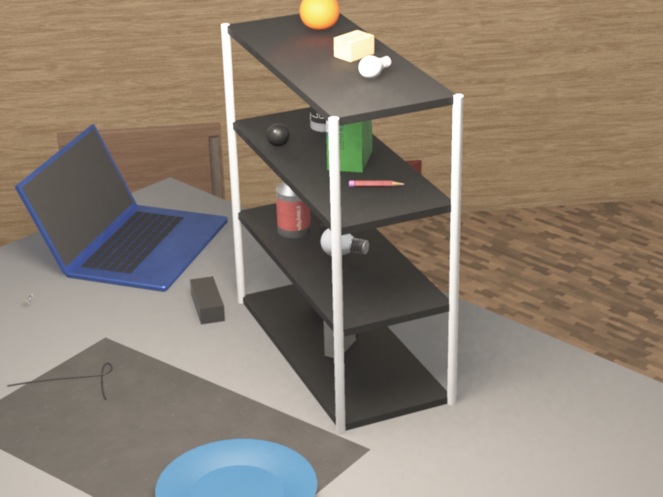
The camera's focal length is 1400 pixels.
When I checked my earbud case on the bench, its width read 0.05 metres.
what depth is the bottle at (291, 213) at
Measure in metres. around 2.49 metres
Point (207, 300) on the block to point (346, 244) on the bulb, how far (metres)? around 0.36 metres
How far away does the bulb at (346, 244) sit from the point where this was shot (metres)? around 2.41 metres
